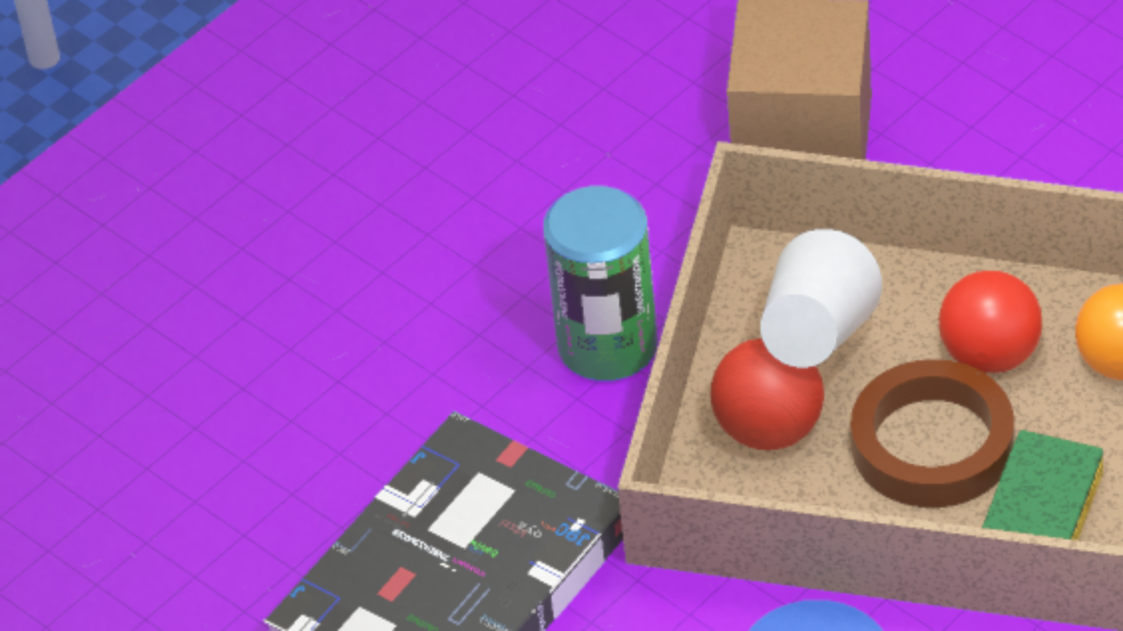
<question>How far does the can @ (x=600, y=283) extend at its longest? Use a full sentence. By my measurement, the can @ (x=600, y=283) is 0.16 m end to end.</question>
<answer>The span of the can @ (x=600, y=283) along its longest direction is 0.16 m.</answer>
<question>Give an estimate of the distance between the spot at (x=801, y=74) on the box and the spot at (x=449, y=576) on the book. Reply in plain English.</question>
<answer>Straight-line distance, the spot at (x=801, y=74) on the box to the spot at (x=449, y=576) on the book: 0.54 m.</answer>
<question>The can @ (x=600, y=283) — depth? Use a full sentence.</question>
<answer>The range from the camera to the can @ (x=600, y=283) is 3.64 m.</answer>
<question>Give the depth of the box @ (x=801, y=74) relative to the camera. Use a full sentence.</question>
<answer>Seen from the camera, the box @ (x=801, y=74) lies at a depth of 3.79 m.</answer>
